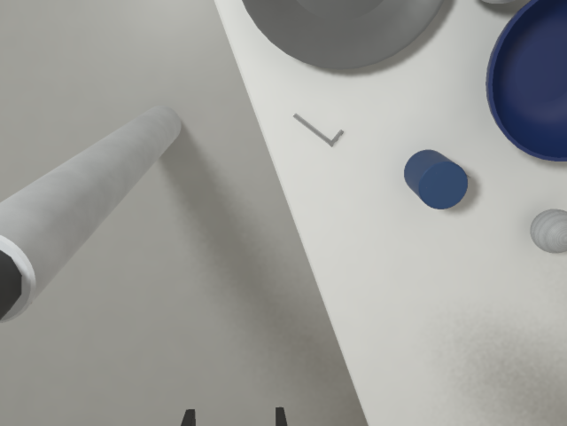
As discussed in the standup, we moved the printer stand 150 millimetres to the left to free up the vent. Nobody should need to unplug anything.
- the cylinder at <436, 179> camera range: 407 millimetres.
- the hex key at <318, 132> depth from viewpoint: 437 millimetres.
